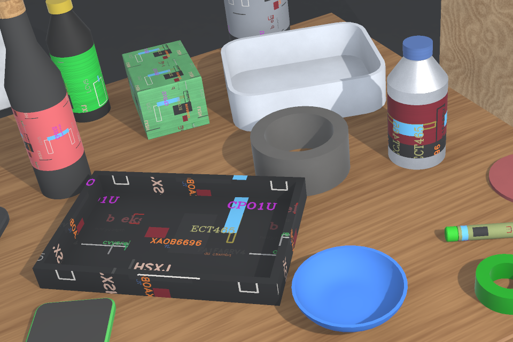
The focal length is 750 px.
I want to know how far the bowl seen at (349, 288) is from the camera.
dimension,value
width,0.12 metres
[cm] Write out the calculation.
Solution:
Physical size ≈ 12.0 cm (from the question)
Edges: (292, 289), (407, 289)
Apparent size = 407 − 292 = 115 px
Distance from the camera = focal length × physical size / apparent size = 750 × 12.0 / 115 = 78.3 cm
